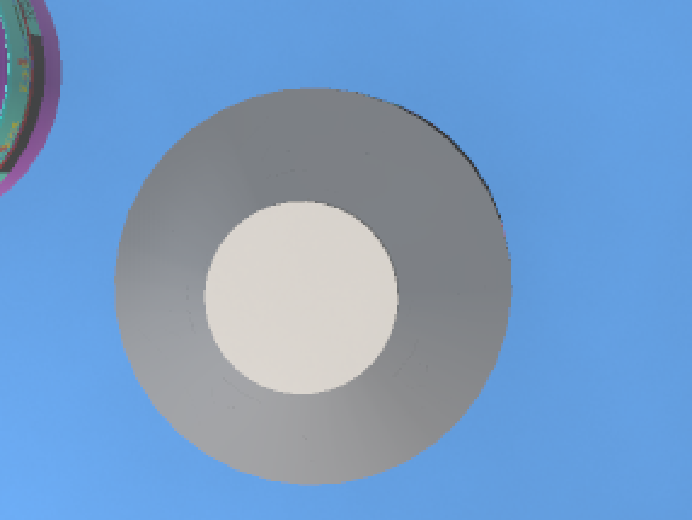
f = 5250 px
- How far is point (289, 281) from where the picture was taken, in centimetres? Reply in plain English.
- Point (289, 281) sits 81.5 centimetres from the camera.
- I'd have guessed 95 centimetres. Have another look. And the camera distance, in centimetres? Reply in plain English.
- In camera coordinates, point (289, 281) has a depth of 81.5 centimetres.
